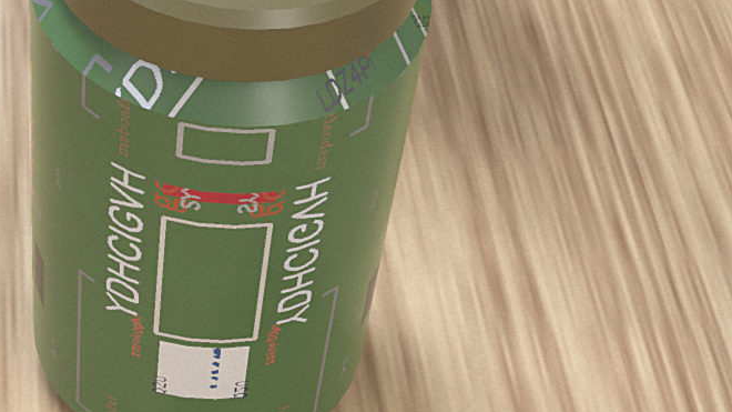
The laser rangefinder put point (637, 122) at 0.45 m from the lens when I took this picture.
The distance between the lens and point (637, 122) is 0.45 m.
